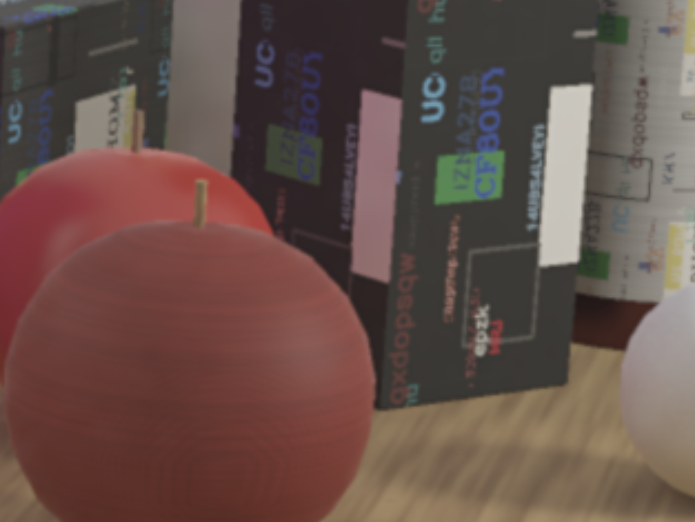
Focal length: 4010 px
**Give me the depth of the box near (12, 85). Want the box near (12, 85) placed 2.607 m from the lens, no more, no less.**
Roughly 1.19 m.

